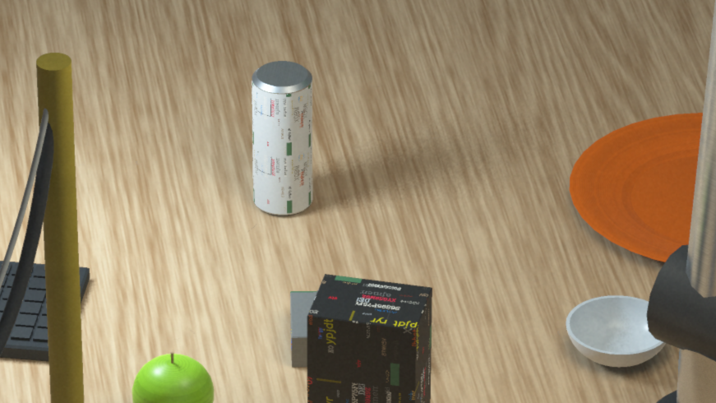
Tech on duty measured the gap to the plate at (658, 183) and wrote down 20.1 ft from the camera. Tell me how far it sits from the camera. 20.1 ft.
